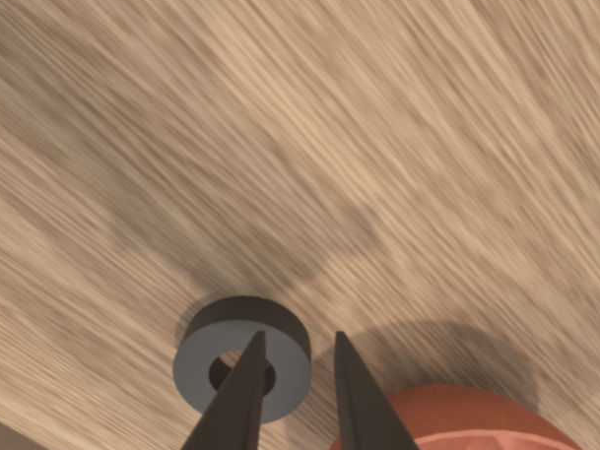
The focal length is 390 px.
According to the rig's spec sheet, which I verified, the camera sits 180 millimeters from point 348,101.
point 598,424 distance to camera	263 millimeters
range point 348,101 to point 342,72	13 millimeters
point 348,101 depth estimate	180 millimeters
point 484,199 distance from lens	199 millimeters
